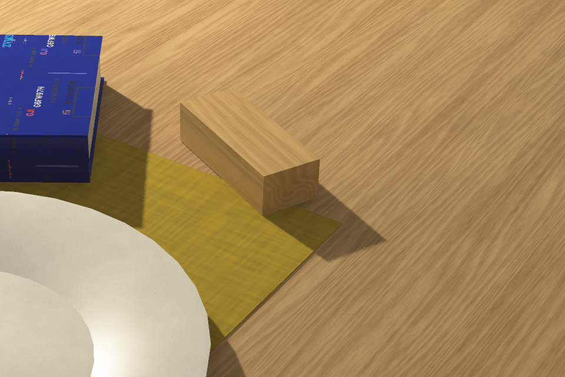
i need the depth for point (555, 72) 86.3 cm or so.
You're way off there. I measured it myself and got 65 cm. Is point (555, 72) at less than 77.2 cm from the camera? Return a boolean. true
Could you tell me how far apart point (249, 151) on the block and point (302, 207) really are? It comes to 3.1 cm.
